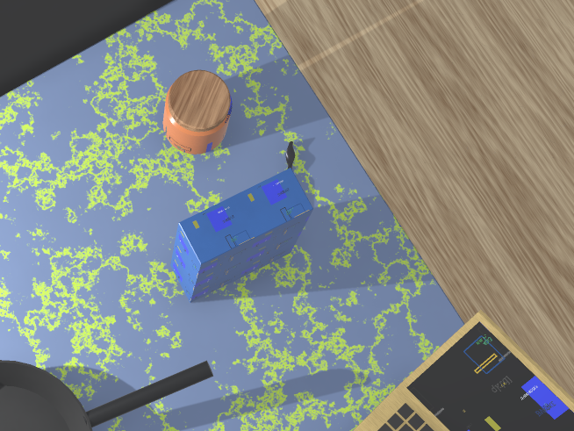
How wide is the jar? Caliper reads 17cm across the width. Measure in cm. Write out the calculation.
Actual size ≈ 17.0 cm (as stated)
So the width is 17.0 cm.
